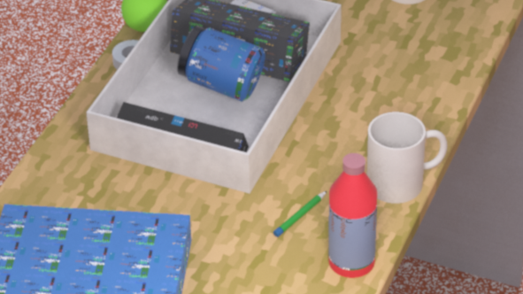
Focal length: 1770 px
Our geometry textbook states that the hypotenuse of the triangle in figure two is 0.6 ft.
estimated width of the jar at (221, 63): 0.3 ft.
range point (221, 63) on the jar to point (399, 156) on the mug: 1 ft.
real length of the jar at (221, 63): 0.4 ft.
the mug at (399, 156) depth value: 8.2 ft.
